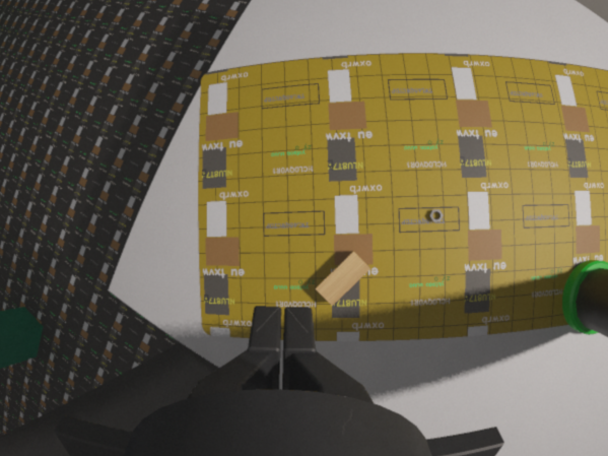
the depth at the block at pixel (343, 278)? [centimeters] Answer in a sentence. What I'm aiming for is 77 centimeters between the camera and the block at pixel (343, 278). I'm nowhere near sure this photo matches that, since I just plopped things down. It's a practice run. The range from the camera to the block at pixel (343, 278) is 35.8 centimeters.
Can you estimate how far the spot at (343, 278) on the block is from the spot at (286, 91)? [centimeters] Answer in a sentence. The straight-line distance between the spot at (343, 278) on the block and the spot at (286, 91) is 22.4 centimeters.
